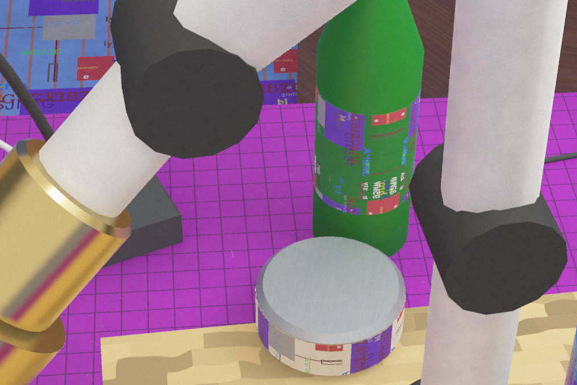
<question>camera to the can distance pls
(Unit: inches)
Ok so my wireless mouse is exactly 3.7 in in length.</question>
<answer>30.7 in</answer>
